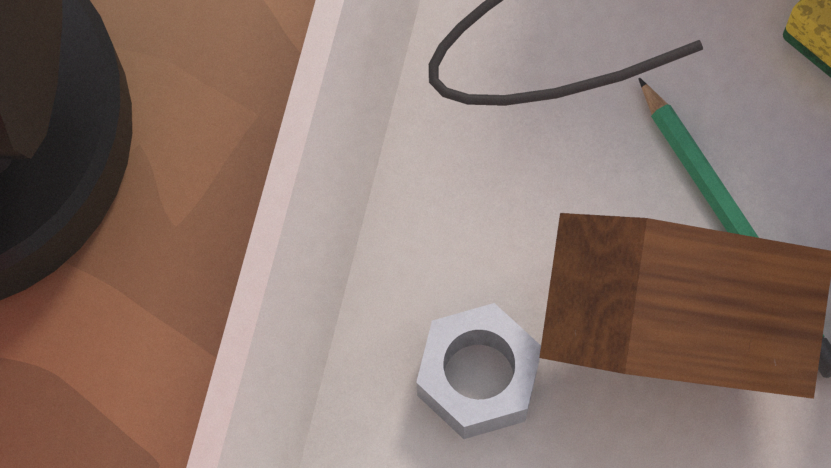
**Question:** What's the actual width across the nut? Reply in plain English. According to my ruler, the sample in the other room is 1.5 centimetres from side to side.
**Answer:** My estimate is 3.9 centimetres.

